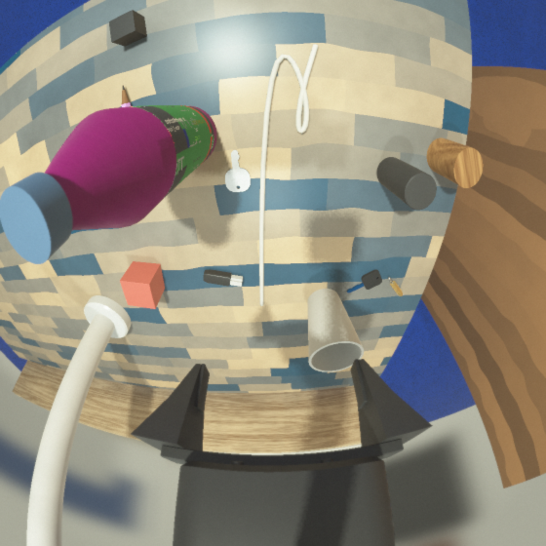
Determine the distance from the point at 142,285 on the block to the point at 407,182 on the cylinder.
29.8 cm.

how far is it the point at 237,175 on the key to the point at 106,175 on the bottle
17.1 cm.

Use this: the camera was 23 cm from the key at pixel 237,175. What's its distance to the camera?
23 cm.

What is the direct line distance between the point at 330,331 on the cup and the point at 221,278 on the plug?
14.4 cm.

